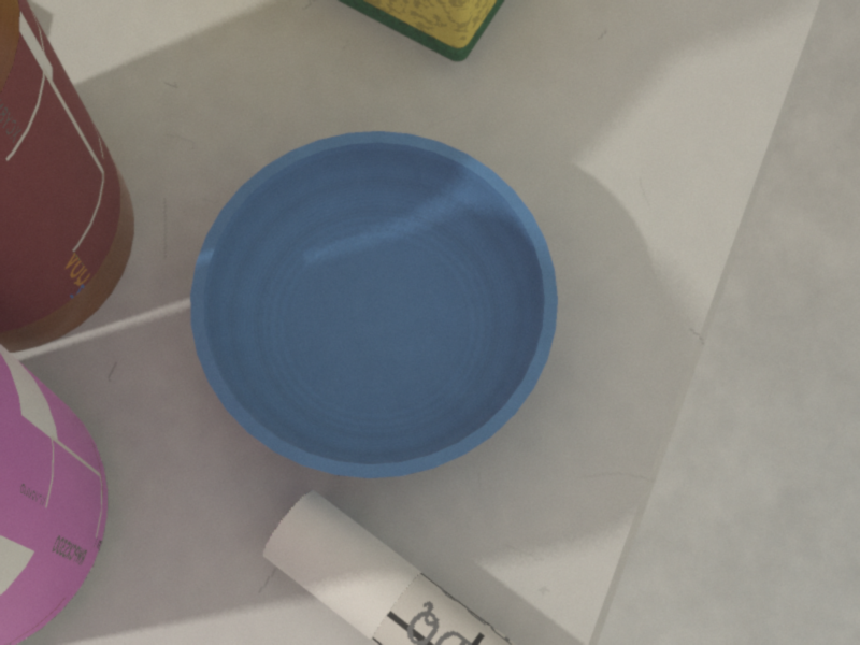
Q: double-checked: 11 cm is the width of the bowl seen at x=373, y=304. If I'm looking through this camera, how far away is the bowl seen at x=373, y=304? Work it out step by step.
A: True size ≈ 11.0 cm (given)
Edge pixels: (190, 304), (557, 304)
Size in the image = 557 − 190 = 367 px
Focal length ≈ 1250 px
Distance = focal length × true size / size in the image = 1250 × 11.0 / 367 = 37.5 cm
